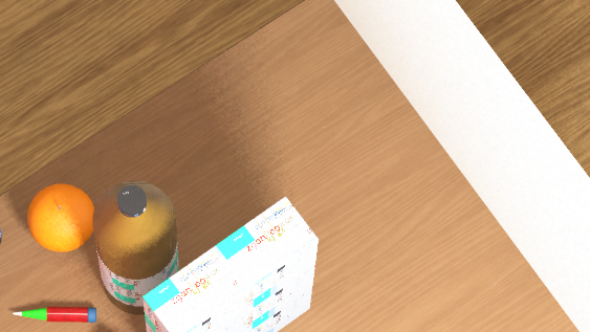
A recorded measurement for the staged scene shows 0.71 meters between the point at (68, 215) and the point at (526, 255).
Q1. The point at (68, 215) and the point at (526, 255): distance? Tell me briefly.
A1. It comes to 0.71 meters.

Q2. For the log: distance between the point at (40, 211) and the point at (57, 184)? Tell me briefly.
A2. Straight line: 0.06 meters.

